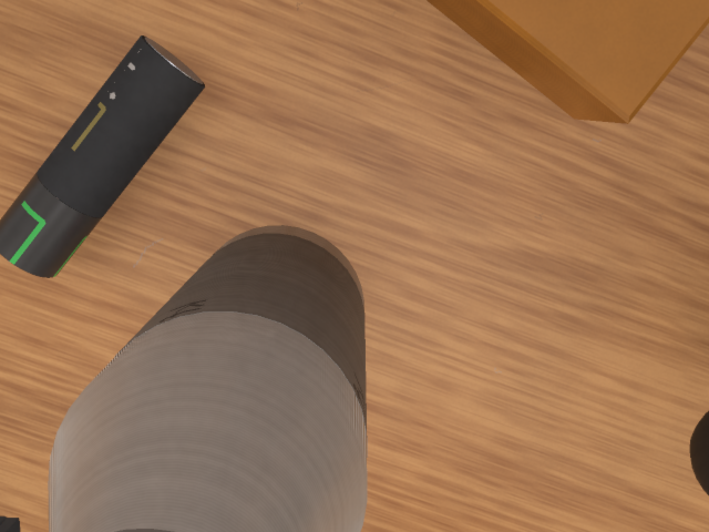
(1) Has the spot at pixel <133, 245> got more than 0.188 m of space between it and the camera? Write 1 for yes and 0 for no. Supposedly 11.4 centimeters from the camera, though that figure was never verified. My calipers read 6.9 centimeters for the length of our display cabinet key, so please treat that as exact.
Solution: 1
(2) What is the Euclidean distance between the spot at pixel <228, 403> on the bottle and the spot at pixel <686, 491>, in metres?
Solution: 0.195 m
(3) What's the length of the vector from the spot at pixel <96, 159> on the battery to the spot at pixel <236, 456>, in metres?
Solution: 0.129 m
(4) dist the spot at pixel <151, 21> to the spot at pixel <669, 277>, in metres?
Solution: 0.17 m
